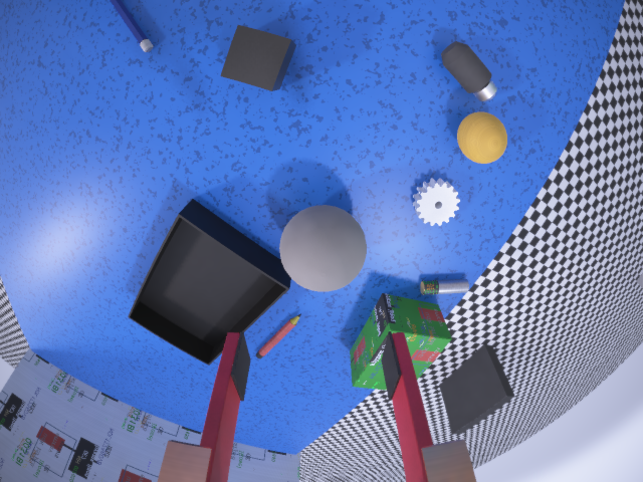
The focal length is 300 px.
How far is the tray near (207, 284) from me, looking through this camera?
0.29 metres
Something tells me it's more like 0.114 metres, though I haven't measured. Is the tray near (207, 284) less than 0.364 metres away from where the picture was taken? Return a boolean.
true
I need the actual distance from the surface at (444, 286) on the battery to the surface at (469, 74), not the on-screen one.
0.195 metres
